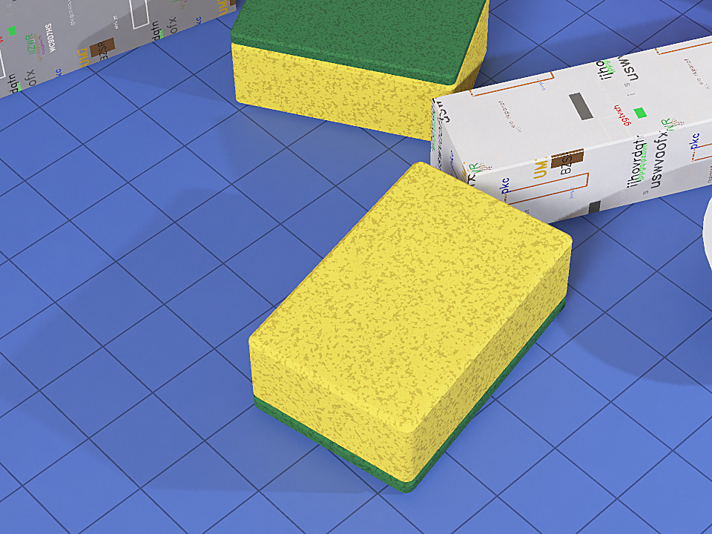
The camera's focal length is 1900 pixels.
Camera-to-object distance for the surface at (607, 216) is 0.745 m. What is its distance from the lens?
0.745 m
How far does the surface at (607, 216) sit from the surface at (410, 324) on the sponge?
0.122 m
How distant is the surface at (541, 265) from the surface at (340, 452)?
0.098 m
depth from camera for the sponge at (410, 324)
0.661 m
